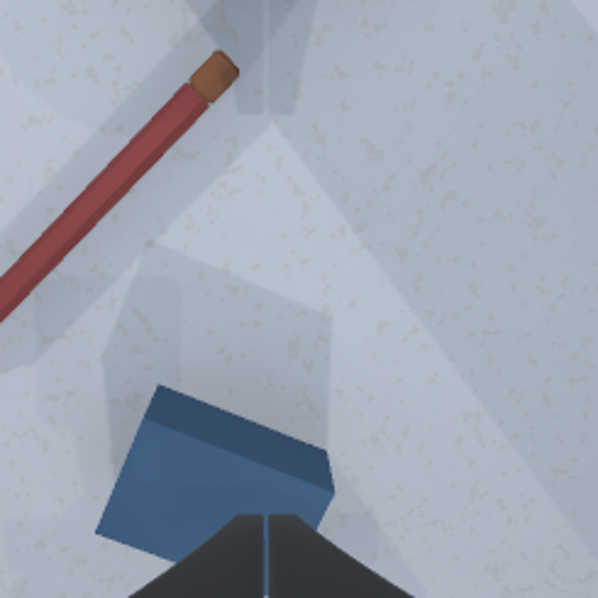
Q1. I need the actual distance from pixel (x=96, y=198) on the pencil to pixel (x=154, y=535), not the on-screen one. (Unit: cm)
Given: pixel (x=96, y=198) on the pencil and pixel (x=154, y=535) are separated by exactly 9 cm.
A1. 9 cm

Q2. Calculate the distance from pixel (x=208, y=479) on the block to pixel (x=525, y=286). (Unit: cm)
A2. 10.2 cm

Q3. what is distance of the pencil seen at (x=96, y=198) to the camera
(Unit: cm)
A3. 15.7 cm

